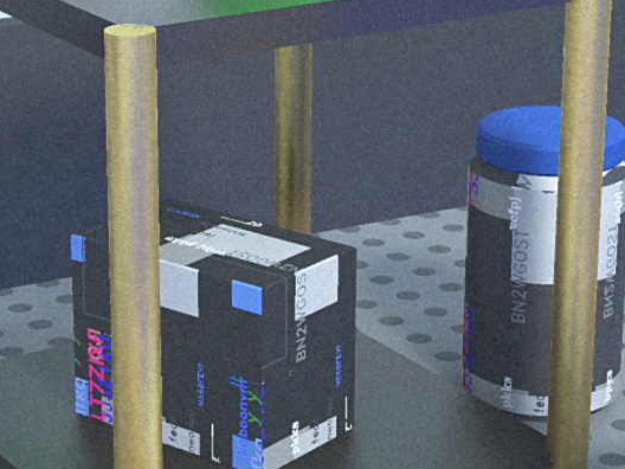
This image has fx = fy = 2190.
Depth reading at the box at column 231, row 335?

37.2 inches

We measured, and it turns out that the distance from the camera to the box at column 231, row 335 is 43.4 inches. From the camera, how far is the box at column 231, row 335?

43.4 inches

